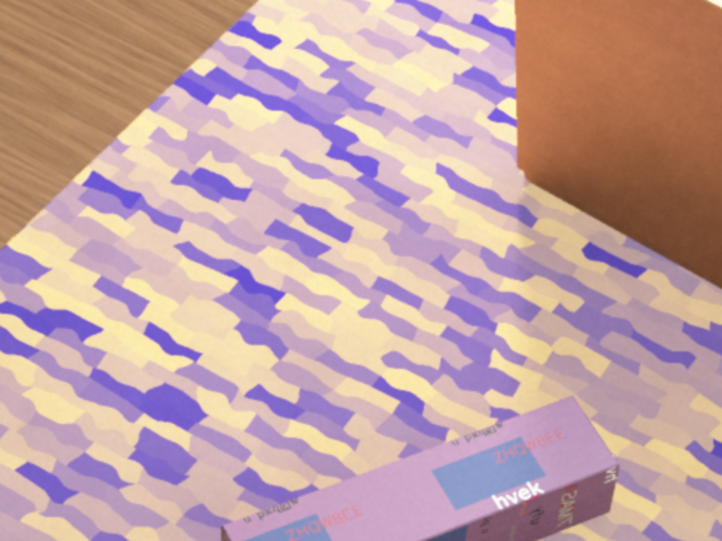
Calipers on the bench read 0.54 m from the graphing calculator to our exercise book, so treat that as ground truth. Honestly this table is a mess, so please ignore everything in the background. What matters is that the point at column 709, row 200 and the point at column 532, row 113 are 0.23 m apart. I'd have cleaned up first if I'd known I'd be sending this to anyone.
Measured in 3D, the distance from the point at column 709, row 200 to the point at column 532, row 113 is 0.23 m.
